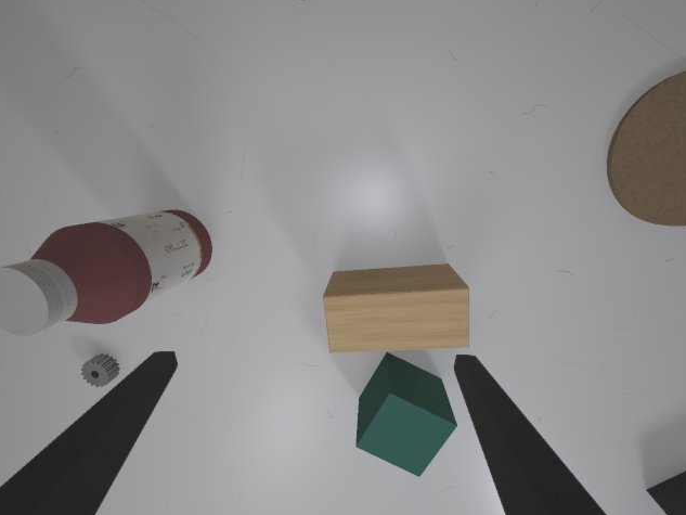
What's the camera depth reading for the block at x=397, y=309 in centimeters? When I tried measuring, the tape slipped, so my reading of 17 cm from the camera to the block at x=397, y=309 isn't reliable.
~17.9 cm
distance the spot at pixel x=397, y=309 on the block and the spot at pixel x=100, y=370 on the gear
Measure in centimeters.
~25.1 cm
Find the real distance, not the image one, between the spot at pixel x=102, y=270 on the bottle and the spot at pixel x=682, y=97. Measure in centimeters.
~32.6 cm
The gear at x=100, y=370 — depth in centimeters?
~25.8 cm
